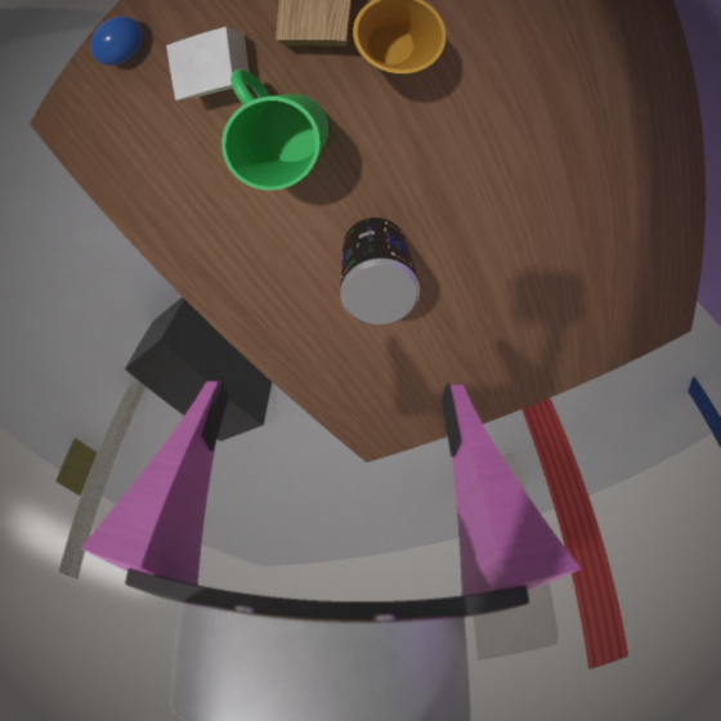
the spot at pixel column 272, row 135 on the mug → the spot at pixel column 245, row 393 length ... 131 cm
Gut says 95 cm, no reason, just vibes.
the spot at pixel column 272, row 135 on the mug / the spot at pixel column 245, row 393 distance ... 131 cm
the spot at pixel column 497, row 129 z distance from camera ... 29 cm
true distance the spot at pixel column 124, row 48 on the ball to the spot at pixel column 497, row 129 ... 39 cm
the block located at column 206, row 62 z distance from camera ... 20 cm
